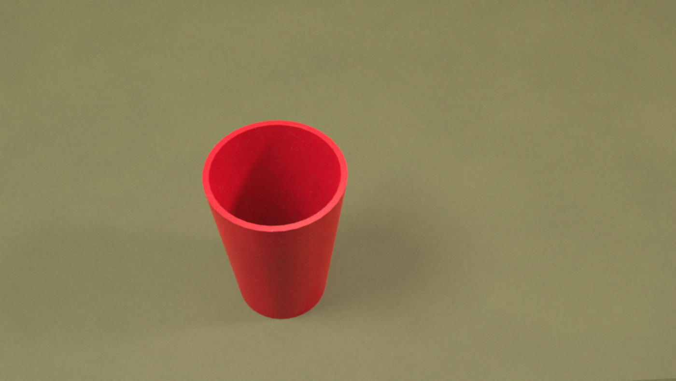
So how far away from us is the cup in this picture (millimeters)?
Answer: 446 mm.
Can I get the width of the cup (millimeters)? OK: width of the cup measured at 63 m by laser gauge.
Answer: 63 m can't be right. It looks like about 63 mm.
